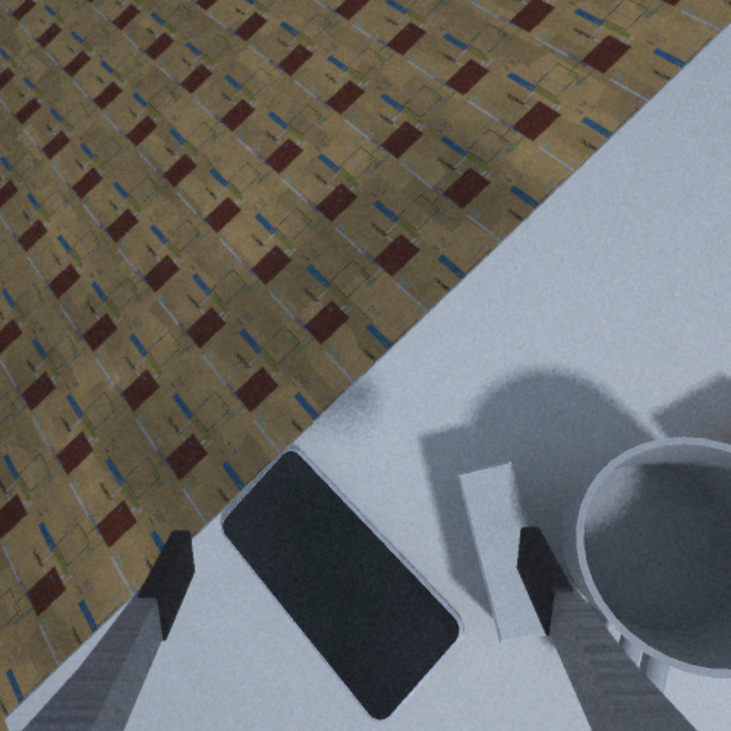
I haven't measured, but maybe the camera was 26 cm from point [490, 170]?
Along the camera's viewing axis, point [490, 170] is 110.5 cm out.
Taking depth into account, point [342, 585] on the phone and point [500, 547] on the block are 10.2 cm apart.
